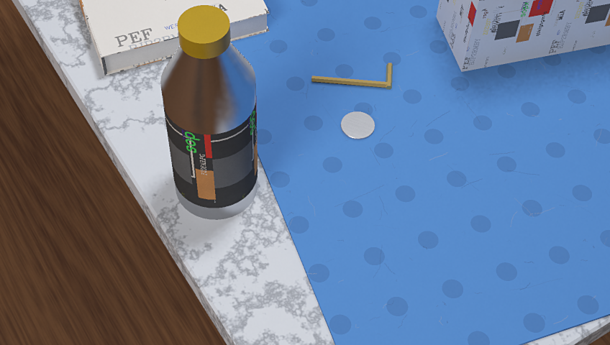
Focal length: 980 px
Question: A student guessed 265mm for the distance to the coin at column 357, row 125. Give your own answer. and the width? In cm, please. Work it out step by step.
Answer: Distance from the camera ~ 72.0 cm
Edges: (341, 125), (374, 125)
Size in pixels = 374 - 341 = 33 px
True size = distance from the camera * size in pixels / focal length = 72.0 * 33 / 980 = 2.4 cm
